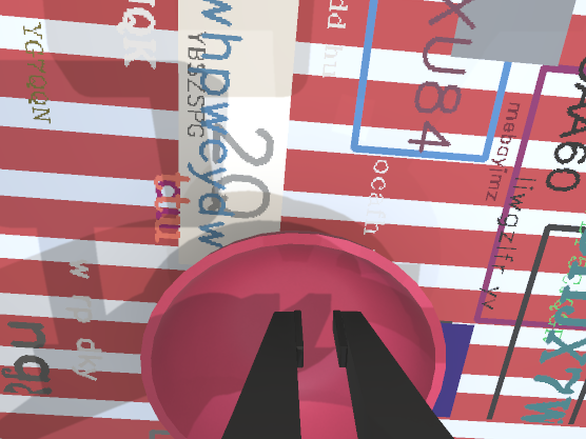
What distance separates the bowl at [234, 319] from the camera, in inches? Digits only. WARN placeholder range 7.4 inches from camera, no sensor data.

6.1

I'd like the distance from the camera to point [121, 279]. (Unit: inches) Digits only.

6

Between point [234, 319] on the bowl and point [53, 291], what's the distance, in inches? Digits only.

2.4

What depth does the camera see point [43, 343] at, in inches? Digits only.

6.3

